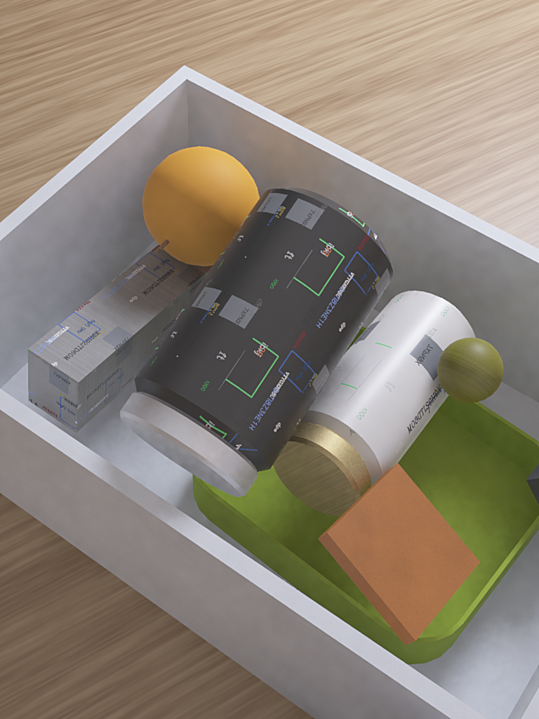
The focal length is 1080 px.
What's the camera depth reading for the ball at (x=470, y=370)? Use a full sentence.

The distance between the lens and the ball at (x=470, y=370) is 22.4 in.

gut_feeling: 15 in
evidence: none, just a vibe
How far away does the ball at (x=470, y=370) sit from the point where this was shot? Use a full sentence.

Along the camera's viewing axis, the ball at (x=470, y=370) is 22.4 in out.

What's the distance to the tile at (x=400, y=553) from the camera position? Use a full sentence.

Along the camera's viewing axis, the tile at (x=400, y=553) is 21.1 in out.

